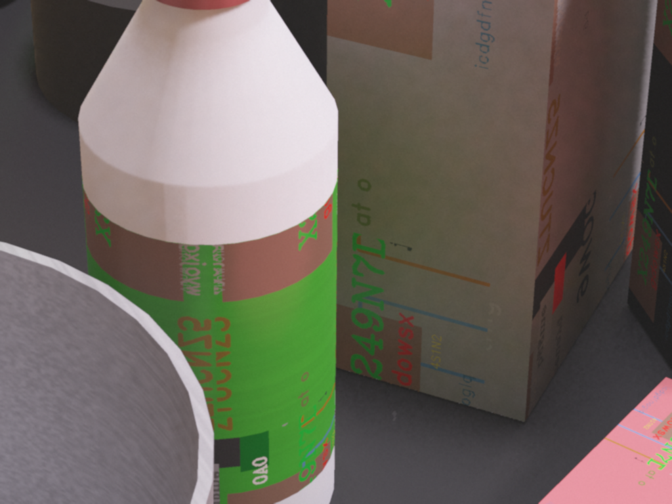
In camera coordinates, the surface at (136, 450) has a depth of 528 mm.
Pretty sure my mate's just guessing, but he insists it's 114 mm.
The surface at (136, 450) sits 528 mm from the camera.
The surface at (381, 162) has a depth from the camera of 601 mm.
